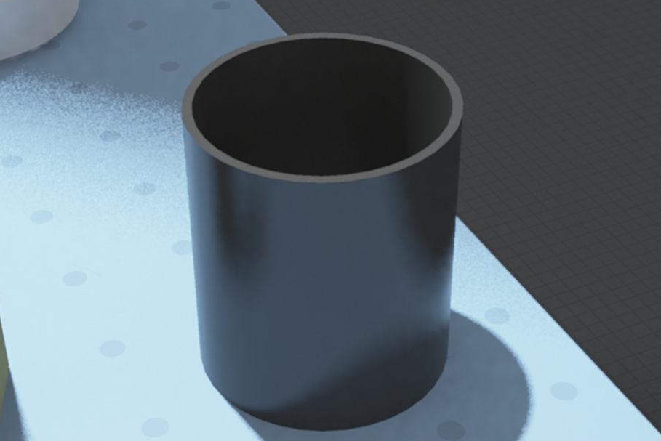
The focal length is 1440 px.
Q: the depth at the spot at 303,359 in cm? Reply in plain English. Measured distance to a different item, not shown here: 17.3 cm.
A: Roughly 42.8 cm from the viewpoint.
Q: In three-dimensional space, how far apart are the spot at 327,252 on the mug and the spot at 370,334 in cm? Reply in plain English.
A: 3.5 cm or so.
